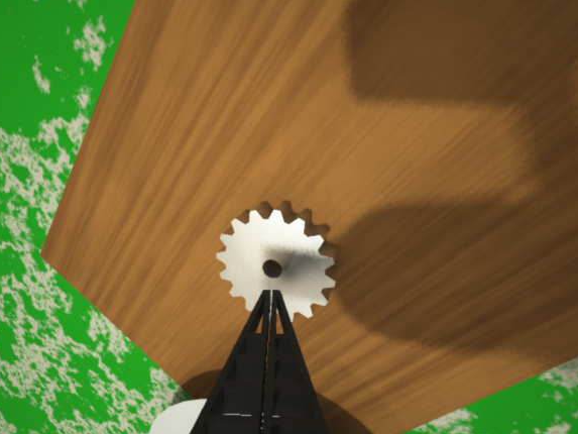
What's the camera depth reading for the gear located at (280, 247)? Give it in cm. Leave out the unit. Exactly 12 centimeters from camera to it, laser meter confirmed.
12
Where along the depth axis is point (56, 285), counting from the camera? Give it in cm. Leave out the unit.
19.2
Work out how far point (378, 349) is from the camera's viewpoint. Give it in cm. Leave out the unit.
13.7
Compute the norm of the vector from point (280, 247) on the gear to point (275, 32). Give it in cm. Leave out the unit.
8.4
